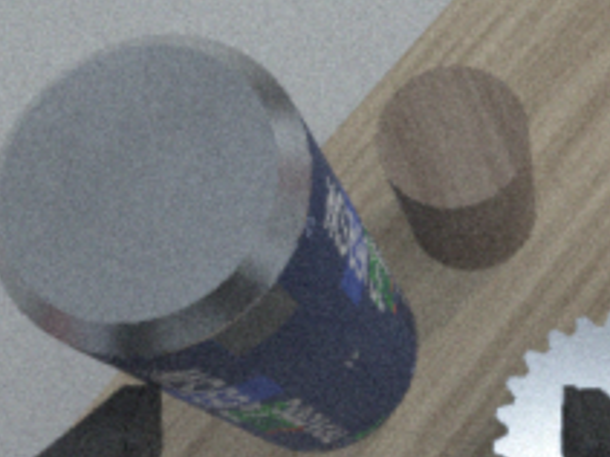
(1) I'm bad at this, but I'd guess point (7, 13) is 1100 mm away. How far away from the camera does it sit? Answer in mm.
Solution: around 351 mm
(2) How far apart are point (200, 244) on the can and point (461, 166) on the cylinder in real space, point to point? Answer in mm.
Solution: around 96 mm
